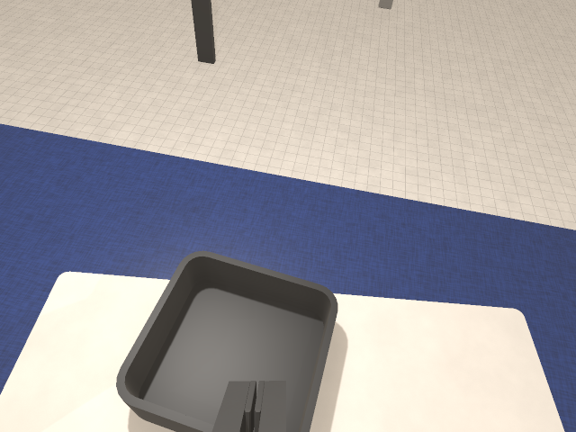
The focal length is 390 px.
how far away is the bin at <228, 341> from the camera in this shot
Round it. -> The camera is 45 cm from the bin at <228, 341>.
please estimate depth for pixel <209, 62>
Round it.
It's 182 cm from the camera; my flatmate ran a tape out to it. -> That's 182 cm.
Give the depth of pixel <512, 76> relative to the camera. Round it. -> 194 cm from the camera.
